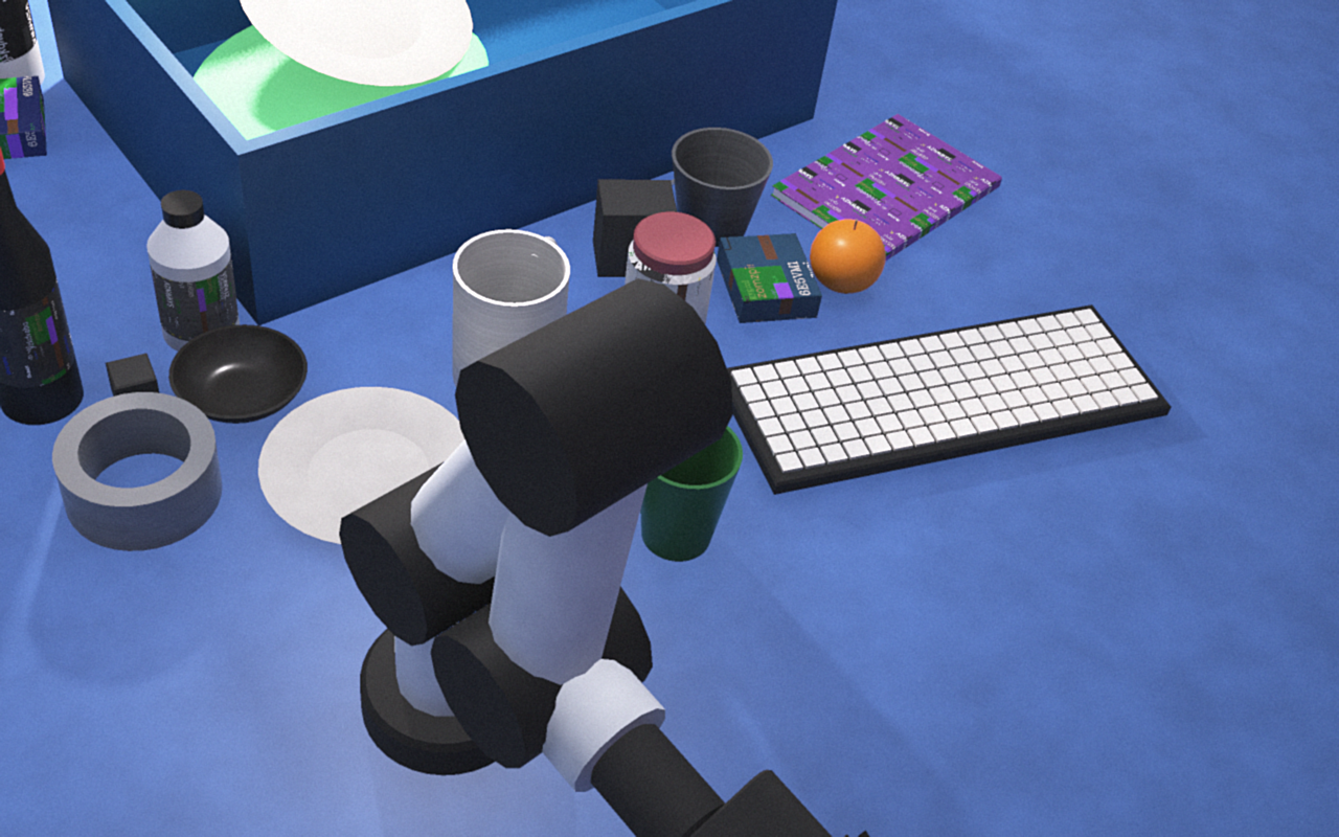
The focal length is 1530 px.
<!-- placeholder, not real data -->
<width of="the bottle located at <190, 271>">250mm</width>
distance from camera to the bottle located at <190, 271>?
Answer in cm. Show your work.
Real span ≈ 5.8 cm
Opposite edges: (151, 275), (230, 262)
Span in pixels = √((230 - 151)² + (275 - 262)²) = 80 px
Distance from the camera = focal length × real span / span in pixels = 1530 × 5.8 / 80 = 110.9 cm
